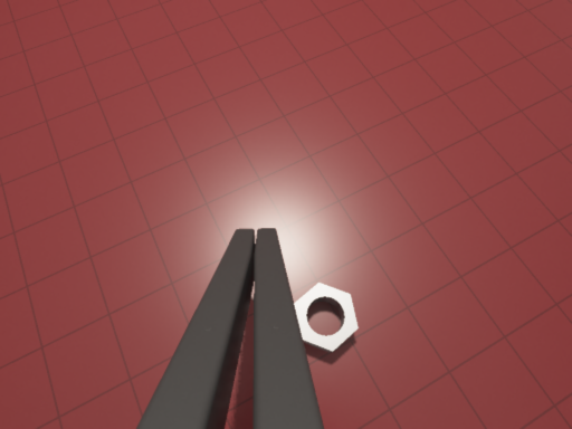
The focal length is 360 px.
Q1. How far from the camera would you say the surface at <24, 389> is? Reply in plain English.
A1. Depth: 16.1 cm.

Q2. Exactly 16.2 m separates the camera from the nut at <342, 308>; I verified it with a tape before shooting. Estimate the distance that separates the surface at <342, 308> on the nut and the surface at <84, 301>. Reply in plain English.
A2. ~12.4 cm

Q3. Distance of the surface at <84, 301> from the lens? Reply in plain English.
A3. Roughly 17.6 cm from the viewpoint.

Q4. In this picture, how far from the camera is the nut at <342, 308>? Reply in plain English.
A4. I think there's been a mix-up: it looks like 16.2 cm, not 16.2 m.

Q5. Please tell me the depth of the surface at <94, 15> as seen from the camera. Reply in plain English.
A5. Approximately 25.3 cm.

